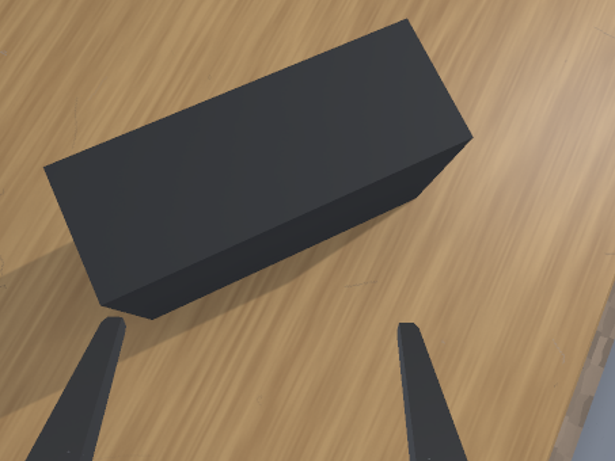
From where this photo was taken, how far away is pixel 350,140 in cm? 17.9 cm.
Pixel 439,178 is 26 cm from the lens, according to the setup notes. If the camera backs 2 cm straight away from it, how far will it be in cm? 28 cm.
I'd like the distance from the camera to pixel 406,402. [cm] 11.7 cm.
